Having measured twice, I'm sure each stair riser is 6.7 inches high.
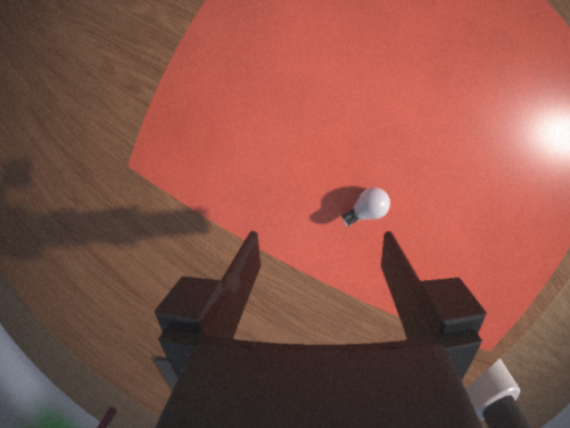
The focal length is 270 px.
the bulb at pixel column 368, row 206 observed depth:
7.3 inches
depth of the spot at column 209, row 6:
6.8 inches
